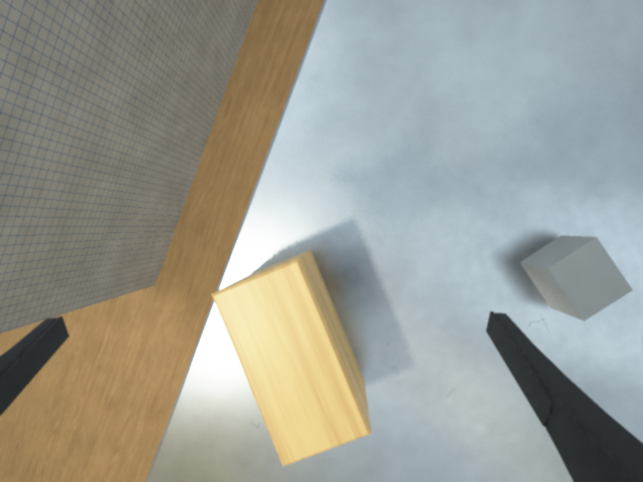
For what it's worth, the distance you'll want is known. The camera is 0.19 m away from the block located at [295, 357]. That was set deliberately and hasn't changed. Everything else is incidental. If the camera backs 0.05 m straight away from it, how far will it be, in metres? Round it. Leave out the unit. 0.24
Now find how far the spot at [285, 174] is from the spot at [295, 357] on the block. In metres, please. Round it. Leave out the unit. 0.12
